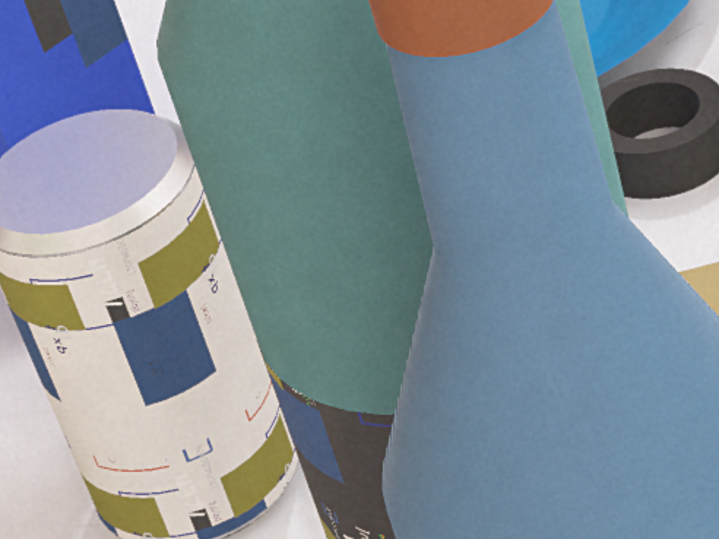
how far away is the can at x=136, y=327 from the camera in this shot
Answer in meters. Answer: 0.693 m or so.
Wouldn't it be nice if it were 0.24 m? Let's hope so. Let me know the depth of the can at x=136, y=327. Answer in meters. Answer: I'd estimate 0.693 m.
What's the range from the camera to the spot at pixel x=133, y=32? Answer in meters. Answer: I'd estimate 1 m.
